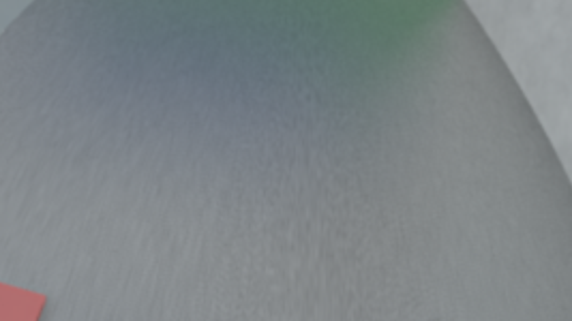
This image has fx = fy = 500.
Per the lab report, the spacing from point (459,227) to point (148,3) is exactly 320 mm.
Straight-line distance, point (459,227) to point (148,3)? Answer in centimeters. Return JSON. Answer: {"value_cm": 32}
